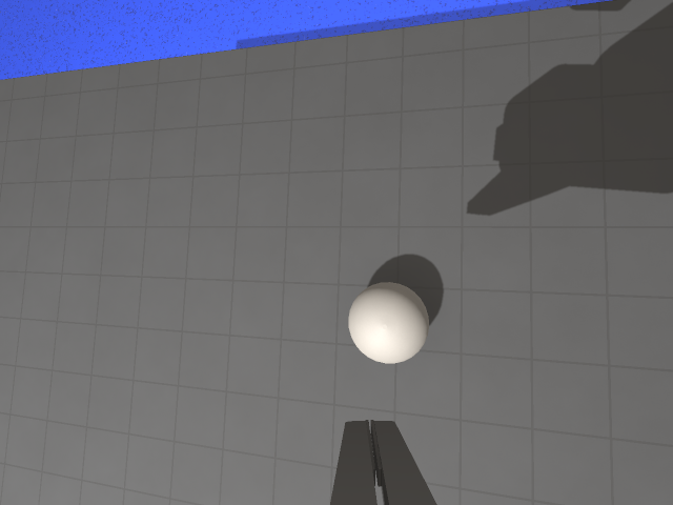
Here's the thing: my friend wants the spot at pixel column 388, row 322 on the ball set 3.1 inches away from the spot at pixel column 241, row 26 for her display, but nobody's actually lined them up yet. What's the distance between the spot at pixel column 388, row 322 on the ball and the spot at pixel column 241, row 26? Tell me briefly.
About 59.2 inches, straight-line.
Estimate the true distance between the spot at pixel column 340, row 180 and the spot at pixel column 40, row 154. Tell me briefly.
Close to 13.2 inches.
